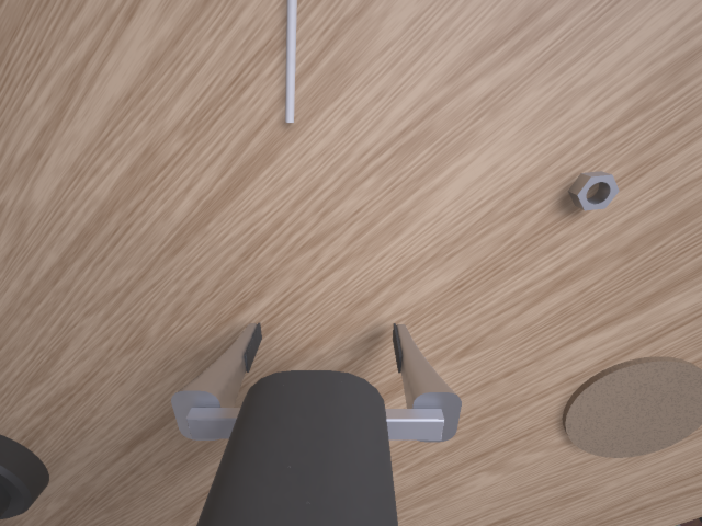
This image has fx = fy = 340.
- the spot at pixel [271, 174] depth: 16.7cm
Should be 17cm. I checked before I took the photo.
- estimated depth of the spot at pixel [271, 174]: 17cm
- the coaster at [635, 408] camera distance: 22.7cm
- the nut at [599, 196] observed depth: 16.6cm
